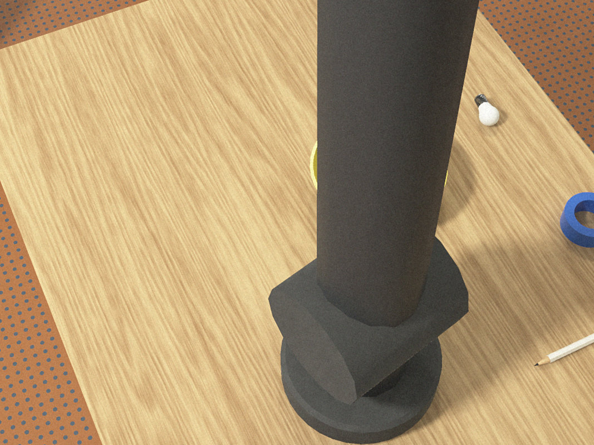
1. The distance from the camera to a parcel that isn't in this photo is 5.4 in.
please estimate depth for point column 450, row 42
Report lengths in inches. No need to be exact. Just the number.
18
